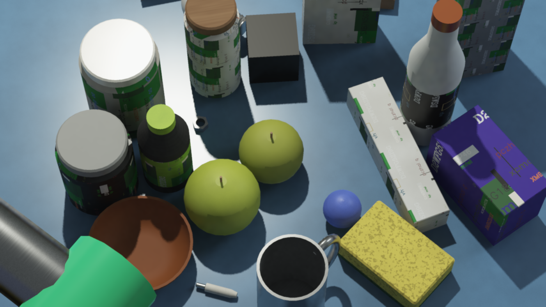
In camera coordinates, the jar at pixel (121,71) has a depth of 141cm.
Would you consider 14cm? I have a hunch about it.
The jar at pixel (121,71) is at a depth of 141cm.
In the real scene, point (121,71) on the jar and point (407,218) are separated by 35cm, point to point.
